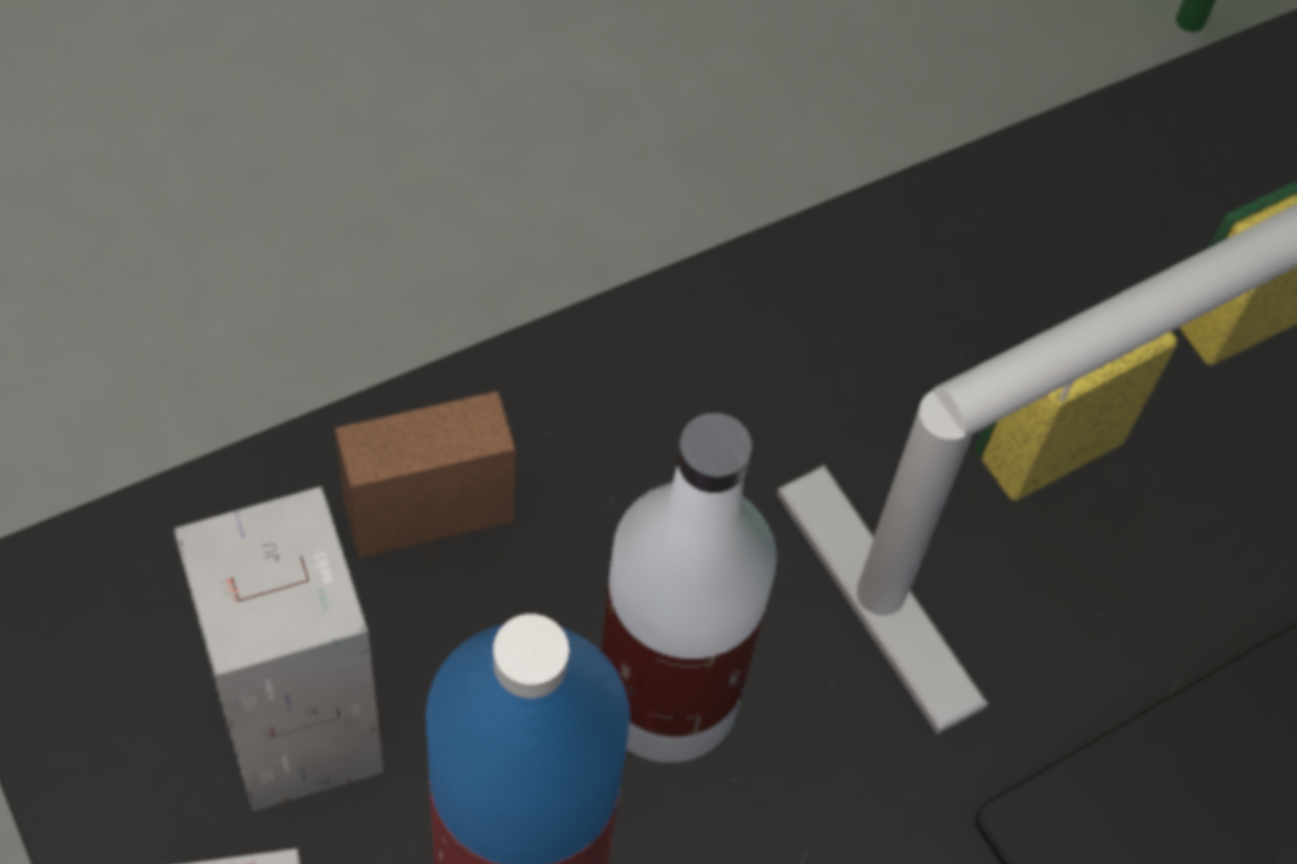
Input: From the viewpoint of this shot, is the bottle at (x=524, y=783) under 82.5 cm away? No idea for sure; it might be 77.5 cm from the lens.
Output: no
